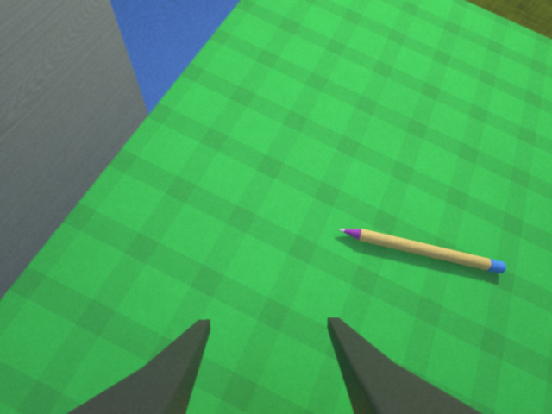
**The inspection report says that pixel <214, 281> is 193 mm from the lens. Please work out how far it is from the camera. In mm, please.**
193

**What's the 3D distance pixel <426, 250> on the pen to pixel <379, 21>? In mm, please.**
211

